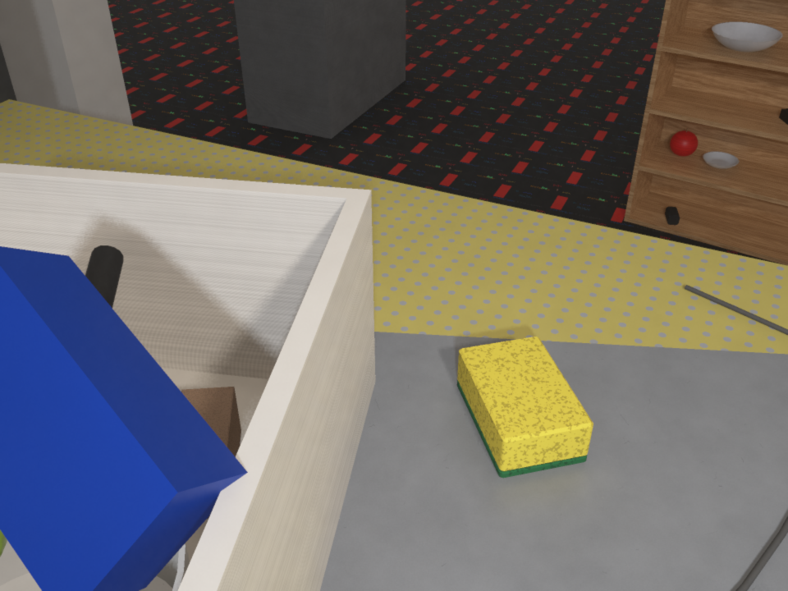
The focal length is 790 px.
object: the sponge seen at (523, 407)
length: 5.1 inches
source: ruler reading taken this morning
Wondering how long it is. 5.1 inches
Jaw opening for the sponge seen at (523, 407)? 3.6 inches
